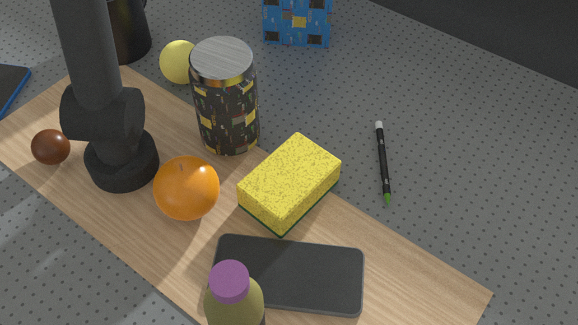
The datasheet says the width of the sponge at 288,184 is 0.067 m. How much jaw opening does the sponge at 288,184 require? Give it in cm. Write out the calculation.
Actual size ≈ 6.7 cm (from the question)
There's nothing to calculate: the width is 6.7 cm.
